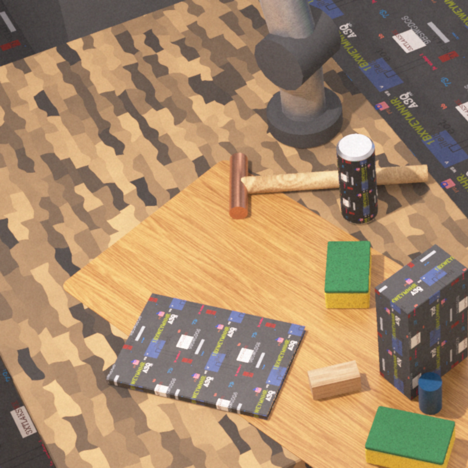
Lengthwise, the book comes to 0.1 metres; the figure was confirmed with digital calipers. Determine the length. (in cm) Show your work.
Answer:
Physical size ≈ 10.0 cm (as stated)
No estimate is needed, so the answer is 10.0 cm.
